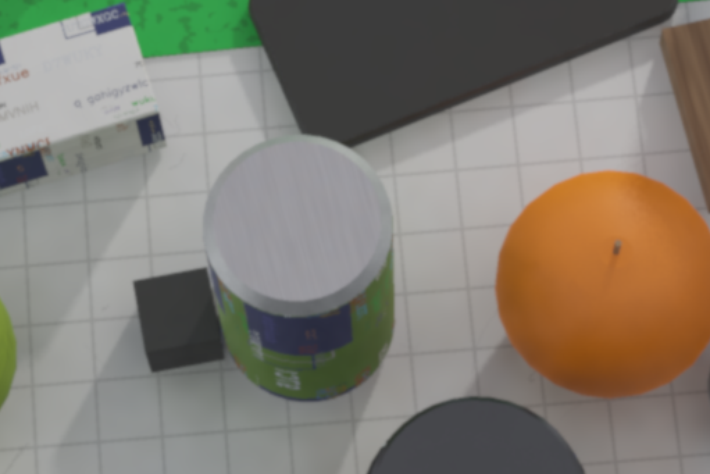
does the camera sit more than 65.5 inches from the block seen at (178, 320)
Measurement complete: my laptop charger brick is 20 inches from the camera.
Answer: no
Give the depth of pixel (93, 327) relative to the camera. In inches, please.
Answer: Pixel (93, 327) sits about 44.1 inches away.
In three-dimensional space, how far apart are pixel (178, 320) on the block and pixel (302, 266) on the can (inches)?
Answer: They're about 4.2 inches apart.
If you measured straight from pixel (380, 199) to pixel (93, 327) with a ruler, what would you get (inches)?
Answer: Just about 6.5 inches.
